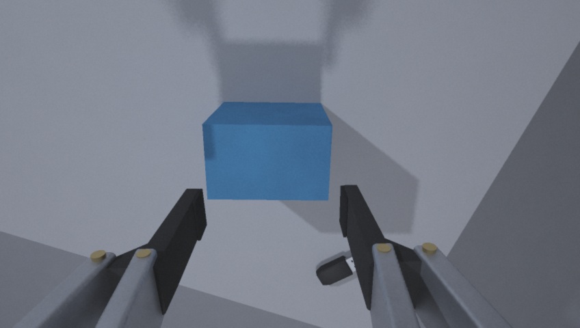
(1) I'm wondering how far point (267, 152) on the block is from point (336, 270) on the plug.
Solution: 15.3 centimetres
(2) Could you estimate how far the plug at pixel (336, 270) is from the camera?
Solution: 30.9 centimetres
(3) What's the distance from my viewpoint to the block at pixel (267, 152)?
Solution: 20.5 centimetres
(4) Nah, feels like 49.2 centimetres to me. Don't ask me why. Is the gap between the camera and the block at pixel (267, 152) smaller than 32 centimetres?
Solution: yes
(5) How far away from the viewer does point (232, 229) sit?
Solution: 30.5 centimetres
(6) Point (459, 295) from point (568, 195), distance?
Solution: 135.3 centimetres
